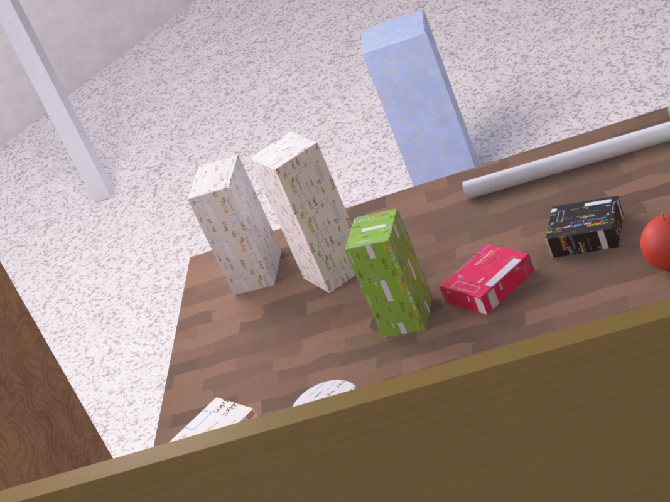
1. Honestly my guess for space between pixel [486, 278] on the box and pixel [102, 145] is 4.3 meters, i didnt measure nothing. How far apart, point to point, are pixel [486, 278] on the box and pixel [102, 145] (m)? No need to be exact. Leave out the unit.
3.6
